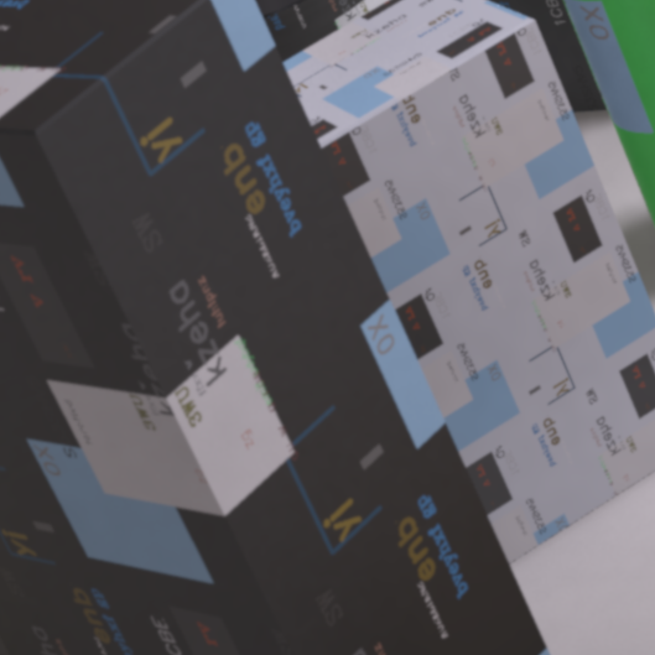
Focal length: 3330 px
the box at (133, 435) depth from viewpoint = 0.696 m
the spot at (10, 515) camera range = 0.757 m
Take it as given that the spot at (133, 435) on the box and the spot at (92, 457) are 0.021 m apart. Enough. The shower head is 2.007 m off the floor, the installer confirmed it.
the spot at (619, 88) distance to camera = 0.938 m
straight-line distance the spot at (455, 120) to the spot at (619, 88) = 0.121 m
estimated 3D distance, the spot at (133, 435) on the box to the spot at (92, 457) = 0.021 m
